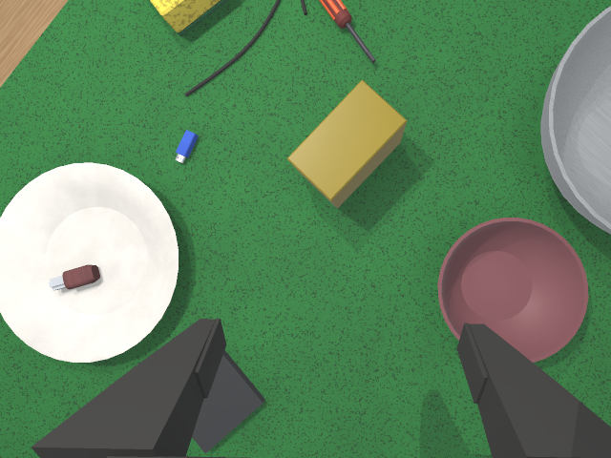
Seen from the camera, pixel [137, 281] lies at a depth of 368 millimetres.
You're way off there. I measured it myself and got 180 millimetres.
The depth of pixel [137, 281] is 180 millimetres.
